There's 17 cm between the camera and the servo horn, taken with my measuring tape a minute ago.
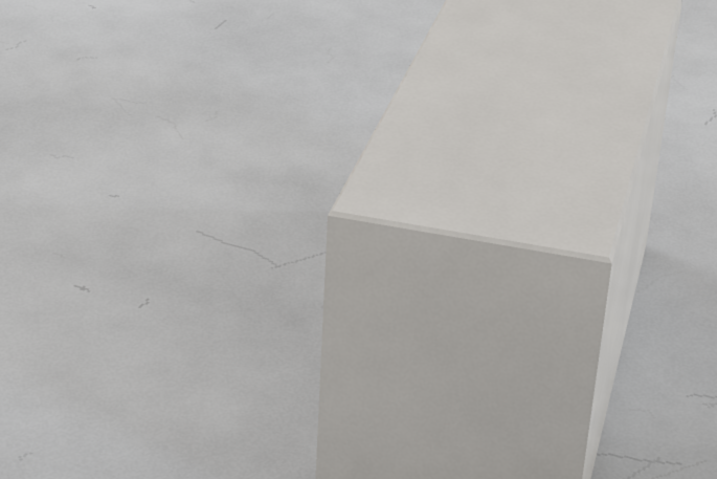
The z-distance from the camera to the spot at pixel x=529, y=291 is 37 cm.
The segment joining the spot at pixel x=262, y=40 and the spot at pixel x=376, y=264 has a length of 26.4 cm.
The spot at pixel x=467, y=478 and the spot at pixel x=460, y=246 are 5.6 cm apart.
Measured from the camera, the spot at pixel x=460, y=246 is 36.9 cm away.
